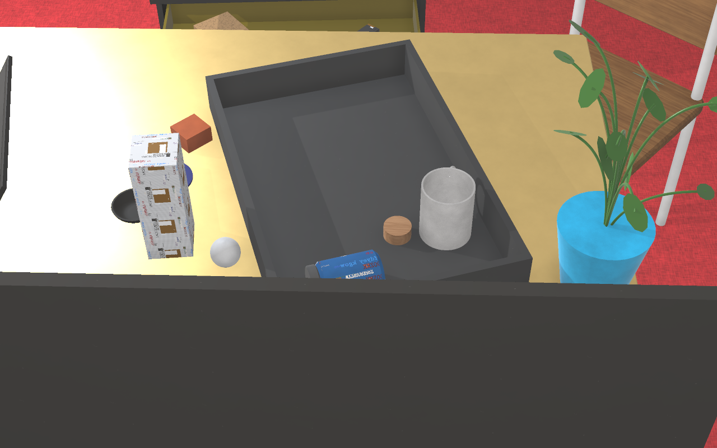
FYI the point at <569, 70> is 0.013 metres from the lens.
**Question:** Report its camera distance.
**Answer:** It looks closer to 2.05 metres, so I'd double-check that 0.013 metres.

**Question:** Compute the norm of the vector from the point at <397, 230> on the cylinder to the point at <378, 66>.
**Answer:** approximately 0.44 metres

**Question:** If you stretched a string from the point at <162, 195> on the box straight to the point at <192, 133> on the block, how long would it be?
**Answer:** approximately 0.3 metres

